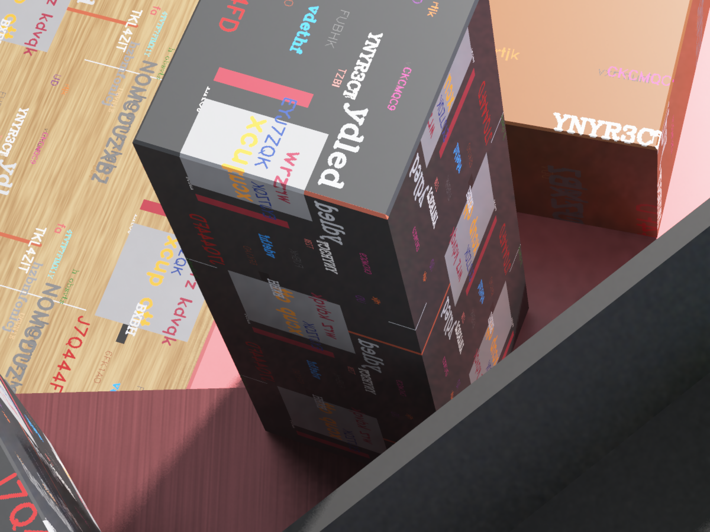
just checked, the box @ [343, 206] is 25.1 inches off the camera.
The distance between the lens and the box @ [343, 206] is 25.1 inches.
